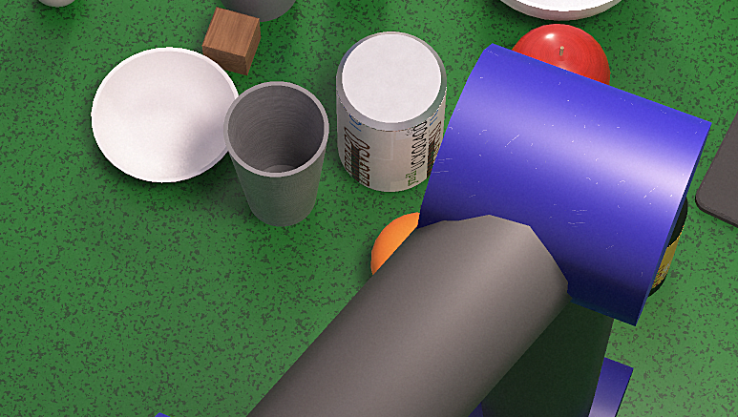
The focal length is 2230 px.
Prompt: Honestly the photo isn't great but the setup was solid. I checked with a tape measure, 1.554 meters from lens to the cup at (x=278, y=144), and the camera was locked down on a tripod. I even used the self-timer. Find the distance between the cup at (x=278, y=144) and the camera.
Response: 1.554 meters.

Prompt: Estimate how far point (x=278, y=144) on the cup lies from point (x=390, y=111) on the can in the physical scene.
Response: 0.11 meters.

